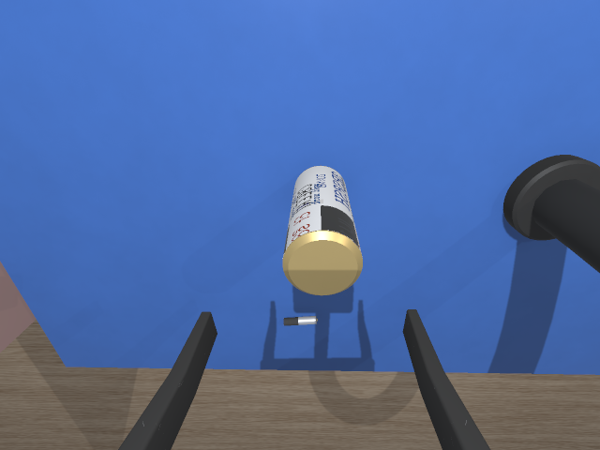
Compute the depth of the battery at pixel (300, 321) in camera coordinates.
0.39m
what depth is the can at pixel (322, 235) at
0.179m
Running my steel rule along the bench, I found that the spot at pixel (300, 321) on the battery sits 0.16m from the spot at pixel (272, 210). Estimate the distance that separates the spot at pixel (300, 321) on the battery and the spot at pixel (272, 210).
0.16m
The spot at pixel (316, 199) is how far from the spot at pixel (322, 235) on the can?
0.049m
